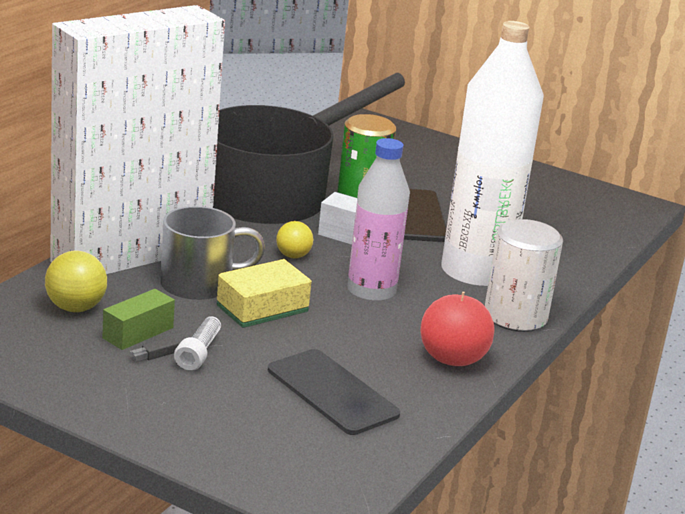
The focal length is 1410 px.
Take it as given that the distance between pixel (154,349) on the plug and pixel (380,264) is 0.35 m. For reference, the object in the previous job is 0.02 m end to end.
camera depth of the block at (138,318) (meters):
1.77
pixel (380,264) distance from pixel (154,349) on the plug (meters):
0.35
